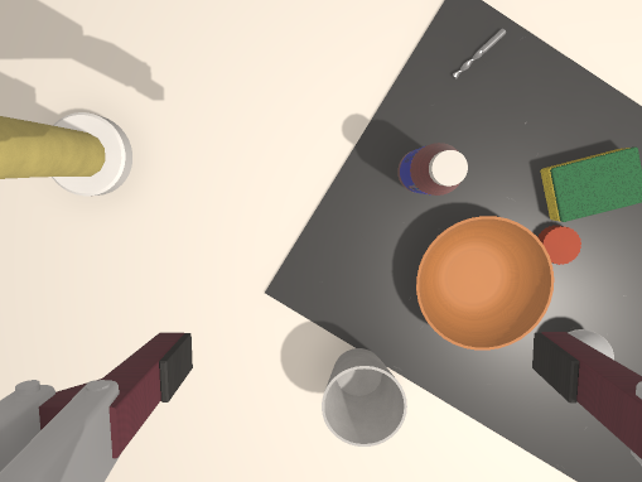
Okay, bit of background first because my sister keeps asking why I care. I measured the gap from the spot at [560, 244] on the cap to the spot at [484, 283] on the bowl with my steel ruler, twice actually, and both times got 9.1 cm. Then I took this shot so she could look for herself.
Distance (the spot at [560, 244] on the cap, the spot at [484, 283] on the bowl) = 9.1 cm.
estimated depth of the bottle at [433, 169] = 39.4 cm.
